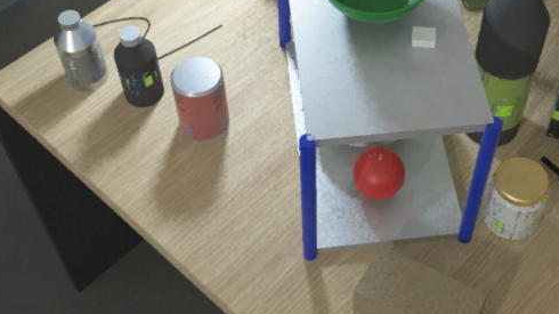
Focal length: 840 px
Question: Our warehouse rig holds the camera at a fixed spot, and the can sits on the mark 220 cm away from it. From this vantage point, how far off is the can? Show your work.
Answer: Distance from the camera = 220.0 cm (from the question)
So the depth is 220.0 cm.
